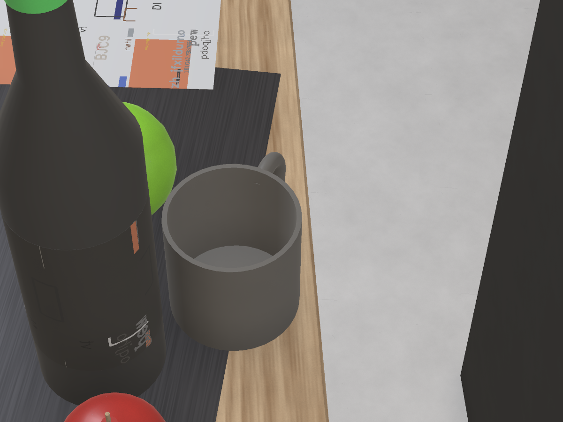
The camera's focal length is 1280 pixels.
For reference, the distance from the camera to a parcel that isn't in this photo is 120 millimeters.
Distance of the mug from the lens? Depth: 813 millimeters.
